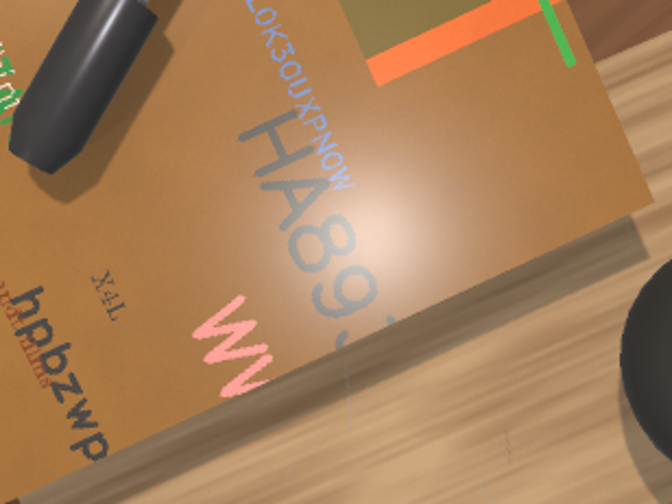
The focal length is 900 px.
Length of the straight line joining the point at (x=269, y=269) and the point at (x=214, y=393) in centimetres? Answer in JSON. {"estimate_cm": 3}
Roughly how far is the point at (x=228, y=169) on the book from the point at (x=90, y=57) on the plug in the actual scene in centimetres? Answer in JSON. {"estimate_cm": 3.7}
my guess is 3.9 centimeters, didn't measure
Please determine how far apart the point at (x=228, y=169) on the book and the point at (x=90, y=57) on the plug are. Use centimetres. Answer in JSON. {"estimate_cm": 3.7}
